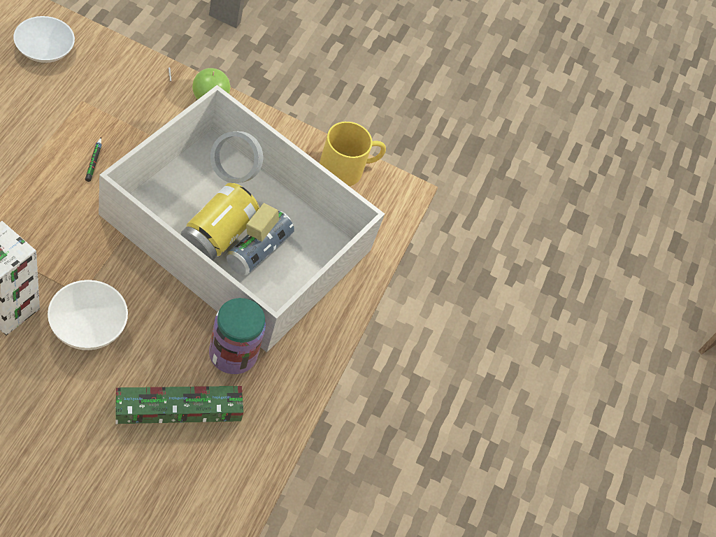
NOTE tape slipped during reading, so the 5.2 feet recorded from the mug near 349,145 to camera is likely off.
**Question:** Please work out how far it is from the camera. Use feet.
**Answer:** 7.2 feet

